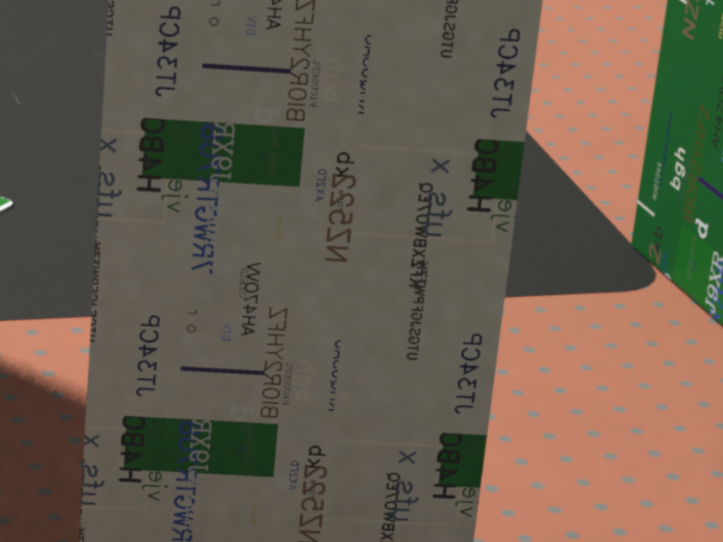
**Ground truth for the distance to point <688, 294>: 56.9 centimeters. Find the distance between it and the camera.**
That's 56.9 centimeters.

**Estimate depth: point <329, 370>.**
Depth: 34.7 centimeters.

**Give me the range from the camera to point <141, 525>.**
It's 35.5 centimeters away.

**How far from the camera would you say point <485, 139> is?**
It's 33.5 centimeters away.

